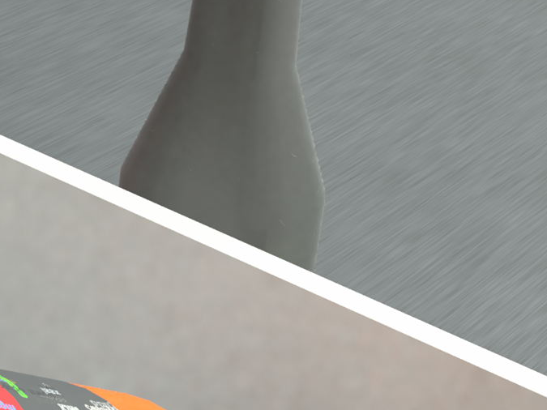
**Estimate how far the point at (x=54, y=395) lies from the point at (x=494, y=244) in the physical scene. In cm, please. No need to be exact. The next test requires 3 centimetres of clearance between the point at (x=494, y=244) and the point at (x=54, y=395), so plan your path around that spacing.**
57 centimetres

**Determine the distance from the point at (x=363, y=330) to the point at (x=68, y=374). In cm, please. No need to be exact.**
10 centimetres

